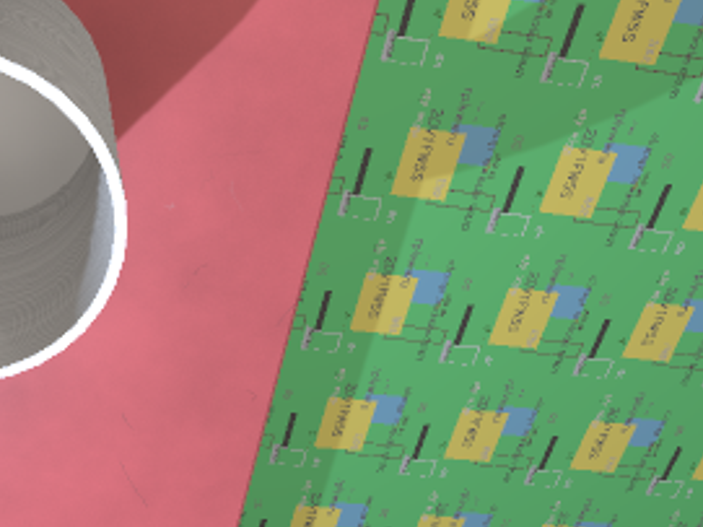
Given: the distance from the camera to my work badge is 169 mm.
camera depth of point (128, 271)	345 mm
